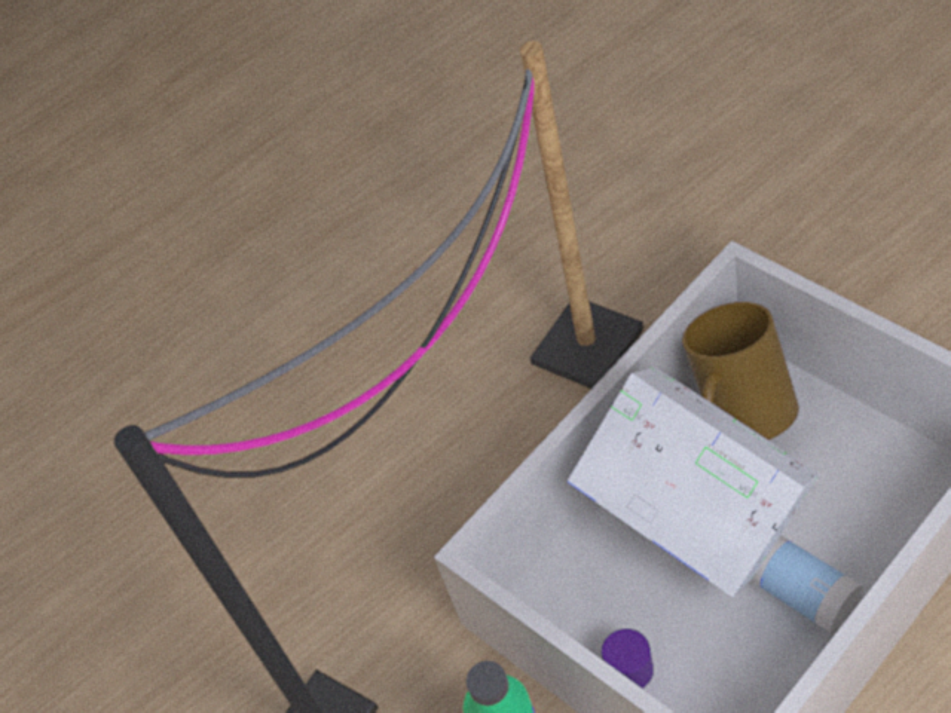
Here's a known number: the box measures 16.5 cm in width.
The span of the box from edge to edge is 16.5 cm.
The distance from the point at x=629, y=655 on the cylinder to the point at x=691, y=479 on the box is 15.4 cm.
